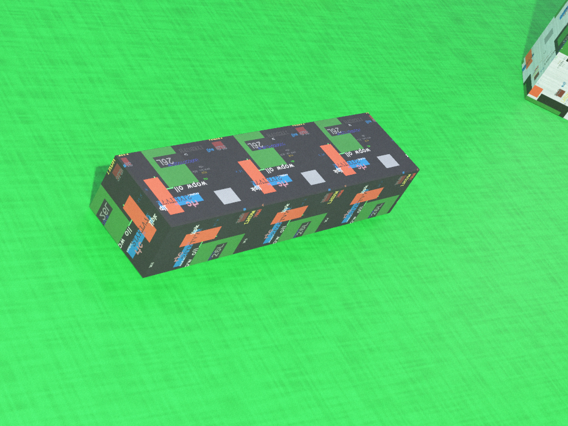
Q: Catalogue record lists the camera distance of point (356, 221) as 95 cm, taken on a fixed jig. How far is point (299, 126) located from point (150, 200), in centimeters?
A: 17.2 cm
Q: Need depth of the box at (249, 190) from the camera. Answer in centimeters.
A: 83.5 cm
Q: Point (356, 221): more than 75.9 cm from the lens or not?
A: Yes
